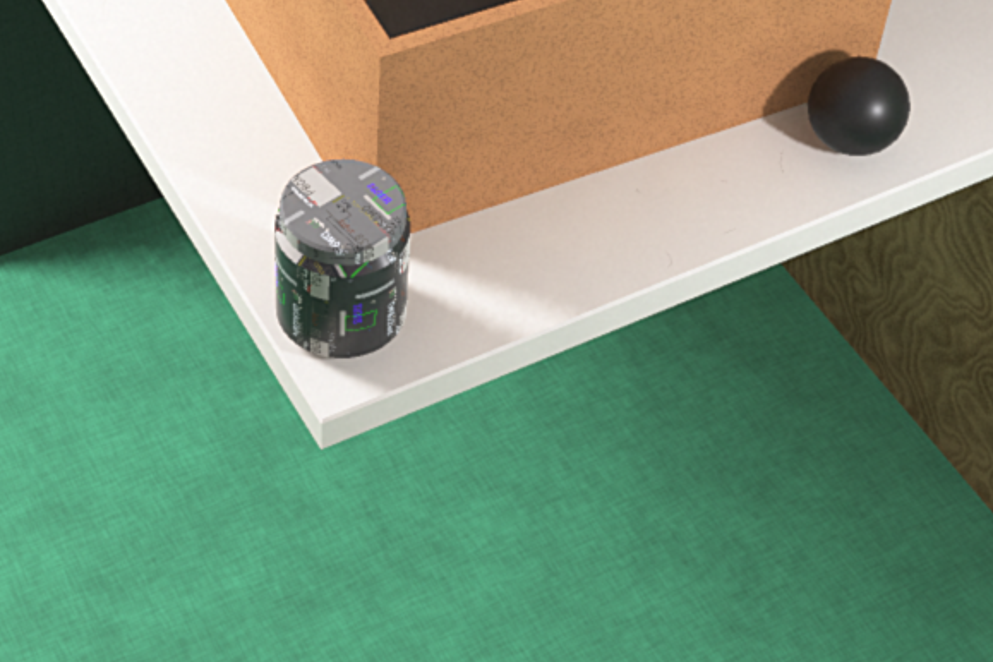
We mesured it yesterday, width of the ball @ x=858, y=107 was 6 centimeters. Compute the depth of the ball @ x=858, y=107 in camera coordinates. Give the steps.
Real span ≈ 6.0 cm (as stated)
Edge pixels: (808, 106), (909, 106)
Span in the image = 909 − 808 = 101 px
Focal length ≈ 2210 px
Depth = focal length × real span ÷ span in the image = 2210 × 6.0 ÷ 101 = 131.3 cm
